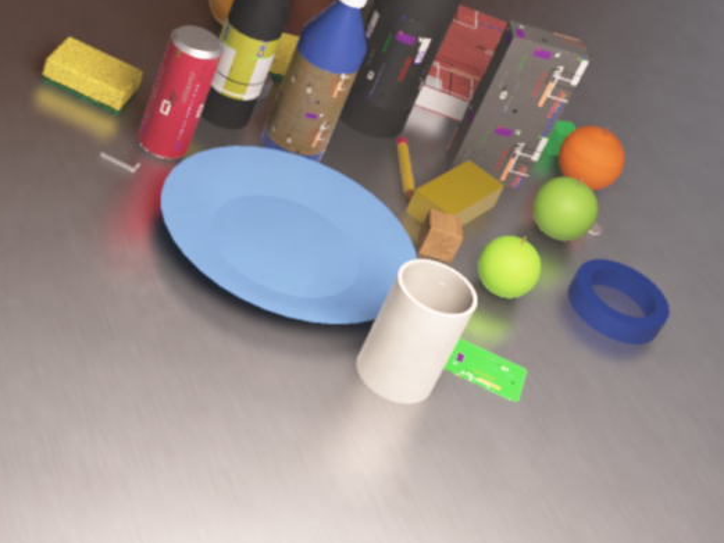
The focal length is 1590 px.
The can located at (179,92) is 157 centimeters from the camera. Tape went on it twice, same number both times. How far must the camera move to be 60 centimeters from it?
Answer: That comes to 97 centimeters.
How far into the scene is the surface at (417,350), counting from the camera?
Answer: It's 142 centimeters away.
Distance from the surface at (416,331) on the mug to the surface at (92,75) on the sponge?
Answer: 47 centimeters
